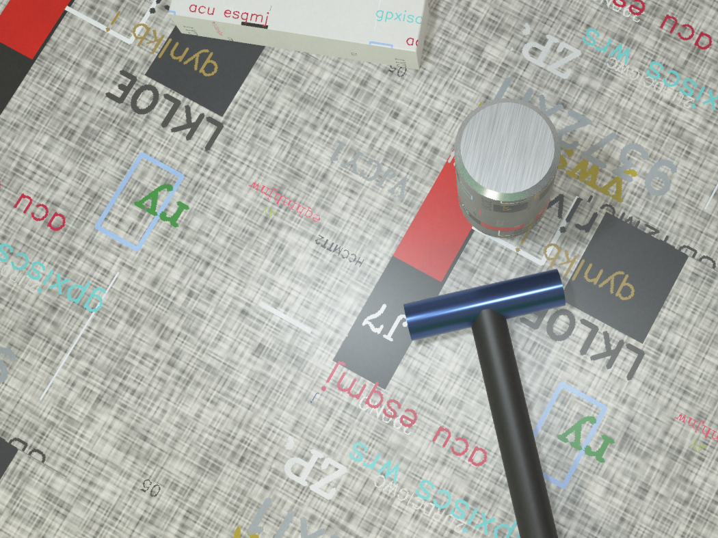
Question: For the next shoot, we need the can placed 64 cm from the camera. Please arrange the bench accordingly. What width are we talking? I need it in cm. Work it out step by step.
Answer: Distance ~ 69.2 cm
Opposite edges: (455, 168), (557, 168)
Apparent span = 557 - 455 = 102 px
Focal length ~ 1120 px
True span = distance * apparent span / focal length = 69.2 * 102 / 1120 = 6.3 cm
